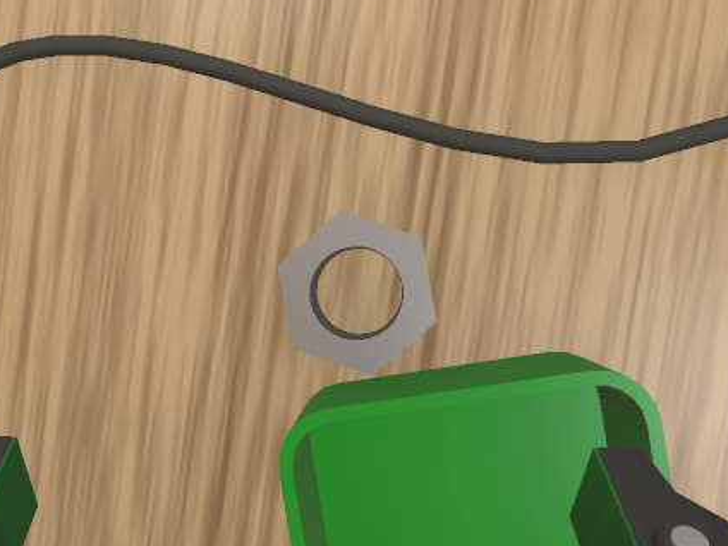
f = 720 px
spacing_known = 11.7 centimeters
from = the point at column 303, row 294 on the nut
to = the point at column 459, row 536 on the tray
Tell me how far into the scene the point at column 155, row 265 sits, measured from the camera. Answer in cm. 29.8
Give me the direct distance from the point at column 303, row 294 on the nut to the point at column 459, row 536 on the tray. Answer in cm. 11.7
